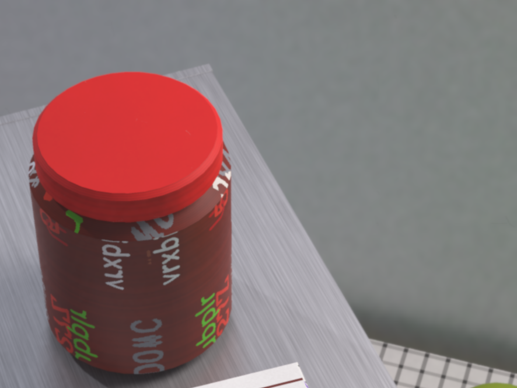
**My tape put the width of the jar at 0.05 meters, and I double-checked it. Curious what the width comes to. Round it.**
The answer is 0.05 meters.

